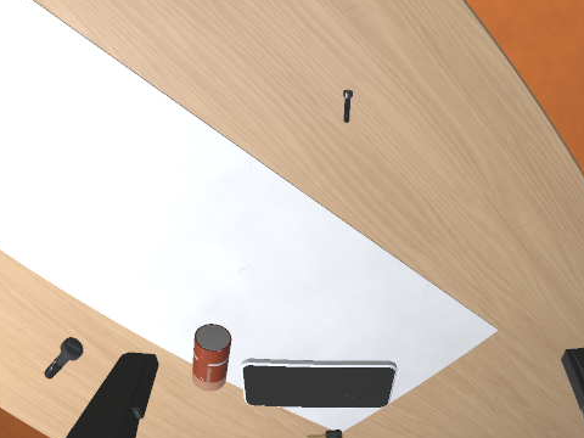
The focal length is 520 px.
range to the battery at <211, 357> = 17.3 in
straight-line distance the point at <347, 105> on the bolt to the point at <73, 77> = 7.5 in
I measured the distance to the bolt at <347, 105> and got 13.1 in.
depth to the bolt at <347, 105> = 13.1 in
